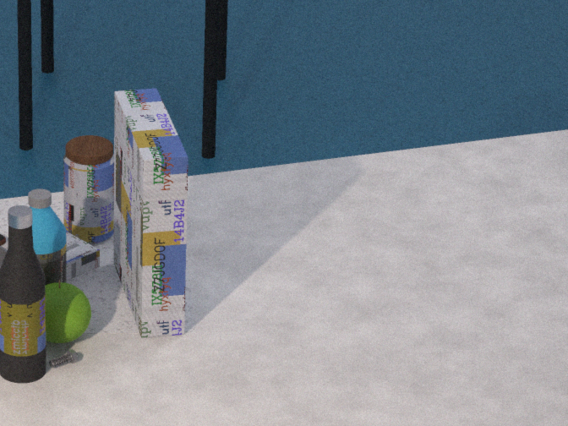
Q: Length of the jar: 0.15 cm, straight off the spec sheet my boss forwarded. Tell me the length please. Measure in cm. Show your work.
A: 0.15 cm can't be right, so I'll go by the picture.
Depth ≈ 348.8 cm
Edge pixels: (88, 135), (88, 243)
Span in the image = 243 - 135 = 108 px
Focal length ≈ 2530 px
Real span = depth × span in the image / focal length = 348.8 × 108 / 2530 = 14.9 cm
